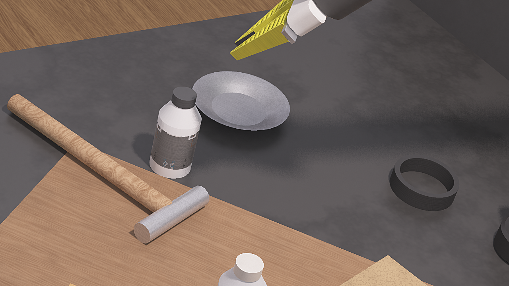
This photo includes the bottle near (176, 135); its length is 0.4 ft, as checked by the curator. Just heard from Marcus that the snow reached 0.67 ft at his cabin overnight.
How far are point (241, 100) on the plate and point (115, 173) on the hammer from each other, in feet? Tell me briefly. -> It comes to 0.9 ft.
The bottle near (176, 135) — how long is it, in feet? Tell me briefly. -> Based on your figure, 0.4 ft.
